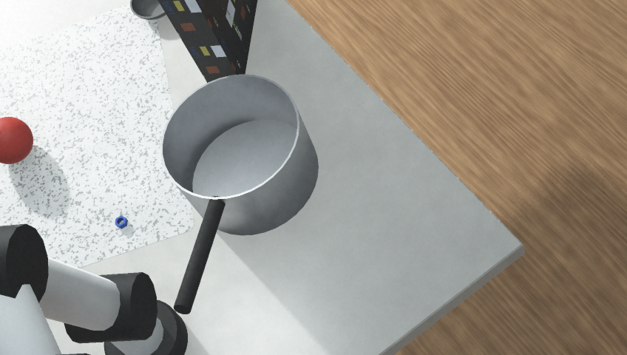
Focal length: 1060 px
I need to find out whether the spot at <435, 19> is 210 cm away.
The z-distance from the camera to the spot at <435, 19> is 245 cm.
